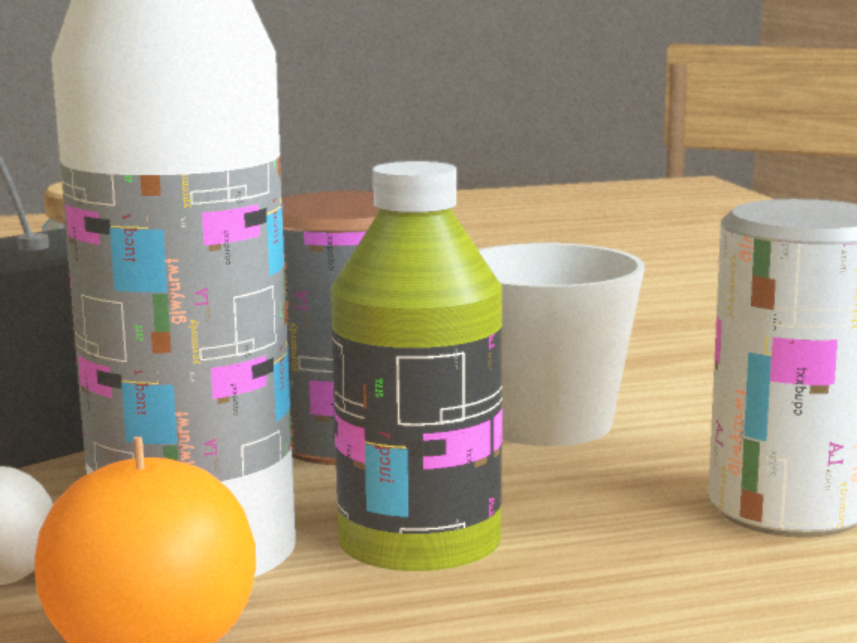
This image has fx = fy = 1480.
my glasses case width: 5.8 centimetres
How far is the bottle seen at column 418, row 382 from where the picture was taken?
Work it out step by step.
Real size ≈ 6.1 cm
Endpoints: (334, 368), (501, 364)
Size in the image = √((501 − 334)² + (368 − 364)²) = 167 px
Distance from the camera = focal length × real size ÷ size in the image = 1480 × 6.1 ÷ 167 = 54.1 cm
